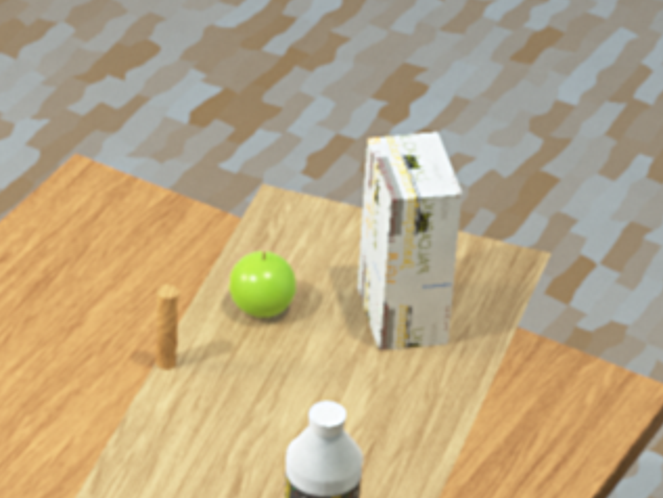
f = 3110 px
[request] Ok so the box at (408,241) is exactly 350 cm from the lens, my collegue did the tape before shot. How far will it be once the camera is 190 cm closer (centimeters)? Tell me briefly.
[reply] Going by the figure you gave, it's 160 cm.
